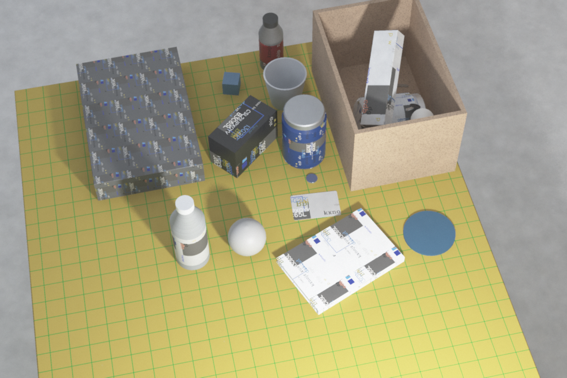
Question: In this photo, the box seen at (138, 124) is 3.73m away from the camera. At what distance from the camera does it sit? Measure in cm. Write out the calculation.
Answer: Distance from the camera = 373.0 cm (from the question)
Answer: 373.0 cm
